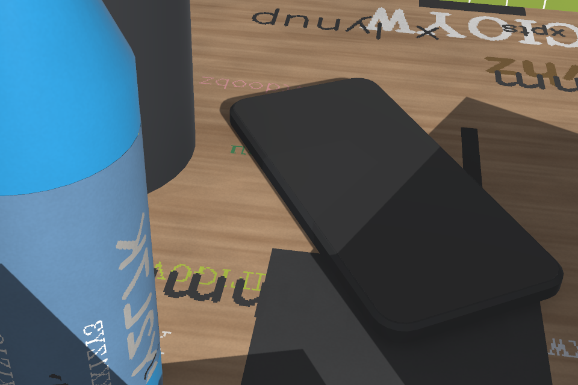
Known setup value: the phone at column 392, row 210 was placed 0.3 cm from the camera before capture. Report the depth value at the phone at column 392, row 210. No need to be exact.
Roughly 0.3 m. The 0.3 cm figure must have the wrong number or unit.
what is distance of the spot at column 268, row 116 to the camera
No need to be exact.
about 0.35 m
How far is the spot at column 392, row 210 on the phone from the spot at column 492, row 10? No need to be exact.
about 0.21 m
